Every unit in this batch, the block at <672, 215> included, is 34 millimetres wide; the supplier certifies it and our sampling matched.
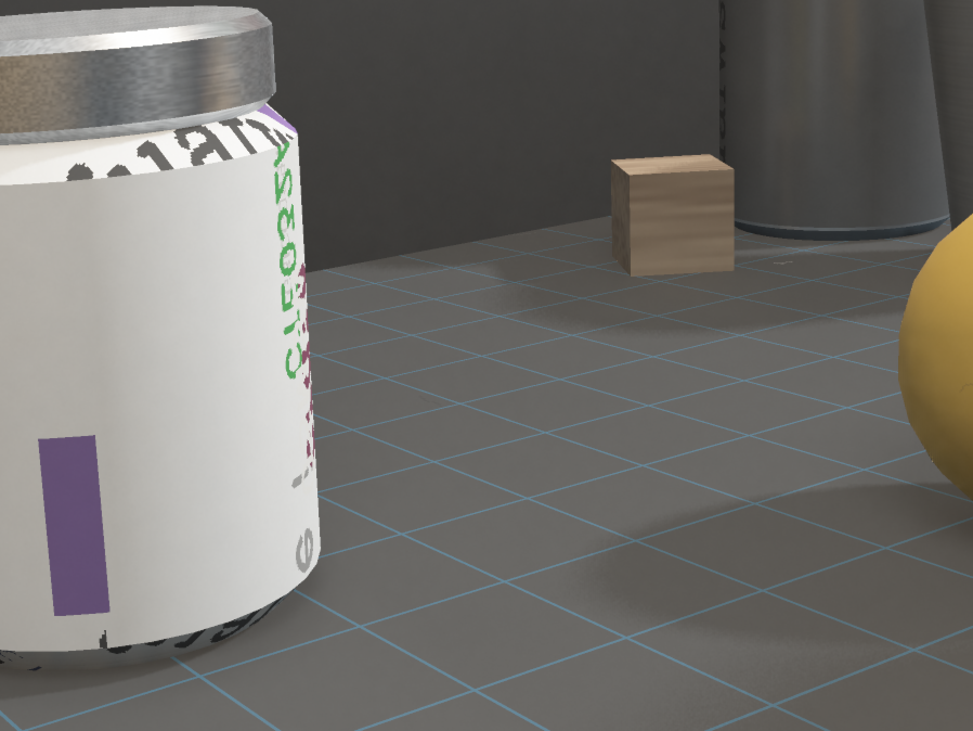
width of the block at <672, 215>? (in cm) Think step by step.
True size = 3.4 cm, as given
No estimate is needed, so the answer is 3.4 cm.
